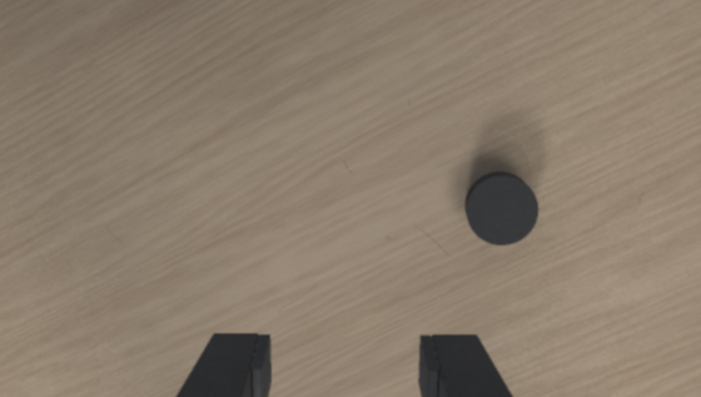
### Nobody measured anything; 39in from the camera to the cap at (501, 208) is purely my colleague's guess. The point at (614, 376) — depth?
approx. 11in

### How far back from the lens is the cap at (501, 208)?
approx. 10in

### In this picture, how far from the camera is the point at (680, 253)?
approx. 10in

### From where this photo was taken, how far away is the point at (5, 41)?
approx. 11in

